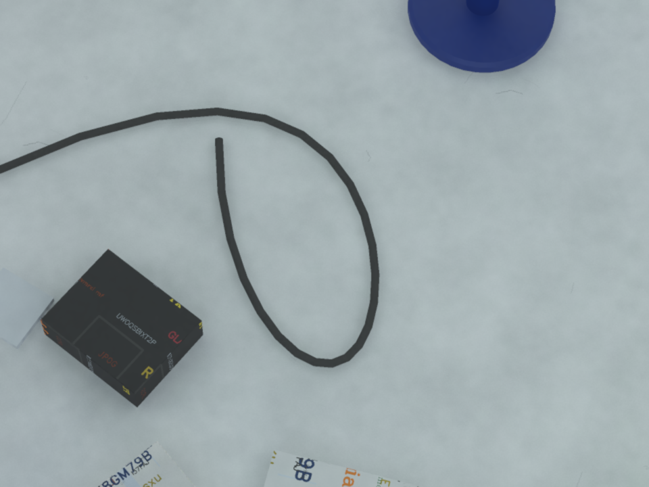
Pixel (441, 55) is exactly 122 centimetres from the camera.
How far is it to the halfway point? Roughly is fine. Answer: 61 centimetres.
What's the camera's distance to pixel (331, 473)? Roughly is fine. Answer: Approximately 109 centimetres.
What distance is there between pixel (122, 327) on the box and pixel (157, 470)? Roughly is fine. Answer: Approximately 9 centimetres.
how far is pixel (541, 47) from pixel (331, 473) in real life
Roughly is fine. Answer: Approximately 33 centimetres.
